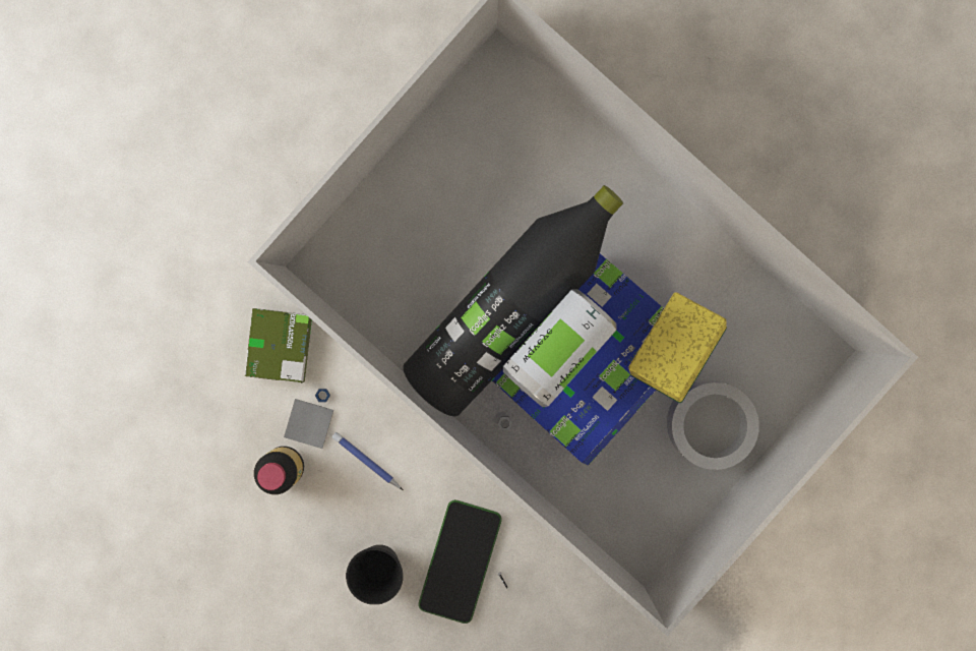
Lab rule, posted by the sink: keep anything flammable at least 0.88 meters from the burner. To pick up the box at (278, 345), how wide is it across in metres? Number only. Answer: 0.07
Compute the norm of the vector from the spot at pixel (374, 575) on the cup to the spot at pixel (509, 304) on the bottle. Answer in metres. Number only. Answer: 0.4
